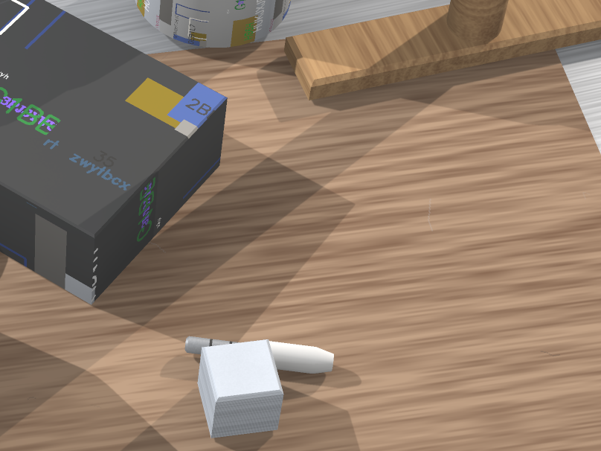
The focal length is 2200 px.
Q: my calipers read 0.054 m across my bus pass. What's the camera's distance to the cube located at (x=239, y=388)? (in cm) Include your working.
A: Actual size ≈ 3.1 cm
Opposite edges: (200, 393), (280, 383)
Apparent size = √((280 - 200)² + (393 - 383)²) = 81 px
Distance = focal length × actual size / apparent size = 2200 × 3.1 / 81 = 84.2 cm
